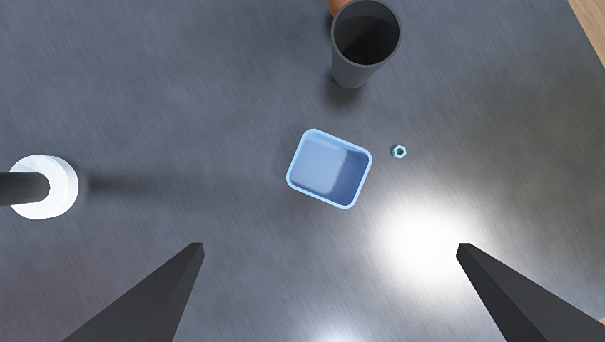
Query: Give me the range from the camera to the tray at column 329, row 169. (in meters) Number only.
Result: 0.407
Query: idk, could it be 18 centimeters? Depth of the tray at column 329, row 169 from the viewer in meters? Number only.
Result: 0.407
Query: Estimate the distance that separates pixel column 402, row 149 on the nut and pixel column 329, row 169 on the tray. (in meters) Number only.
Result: 0.106
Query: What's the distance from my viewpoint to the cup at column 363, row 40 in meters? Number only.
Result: 0.374
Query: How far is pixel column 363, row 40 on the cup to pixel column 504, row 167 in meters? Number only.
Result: 0.268
